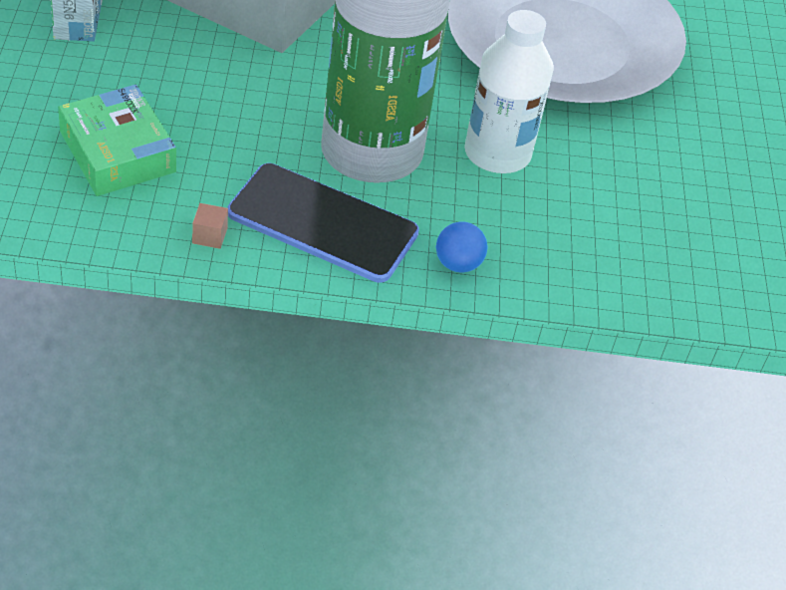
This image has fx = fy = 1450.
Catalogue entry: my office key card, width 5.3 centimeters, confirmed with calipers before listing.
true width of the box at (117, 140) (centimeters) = 8
